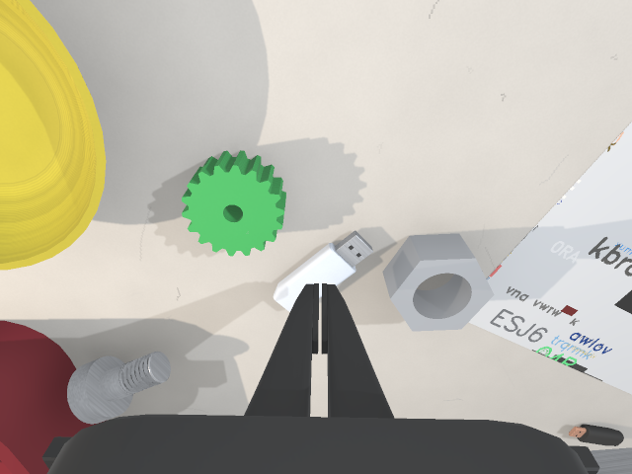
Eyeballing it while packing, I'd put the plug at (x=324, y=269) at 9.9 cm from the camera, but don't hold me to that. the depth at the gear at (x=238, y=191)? 14.5 cm
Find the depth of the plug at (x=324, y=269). 17.5 cm
